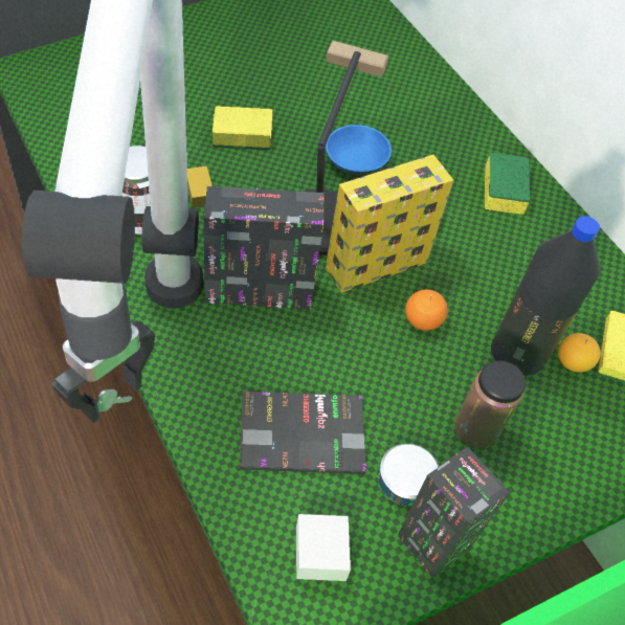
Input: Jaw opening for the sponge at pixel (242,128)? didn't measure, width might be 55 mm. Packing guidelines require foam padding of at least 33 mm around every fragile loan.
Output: 107 mm
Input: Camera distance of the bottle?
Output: 1187 mm
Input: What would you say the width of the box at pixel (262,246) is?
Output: 172 mm
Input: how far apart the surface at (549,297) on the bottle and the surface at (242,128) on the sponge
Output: 668 mm
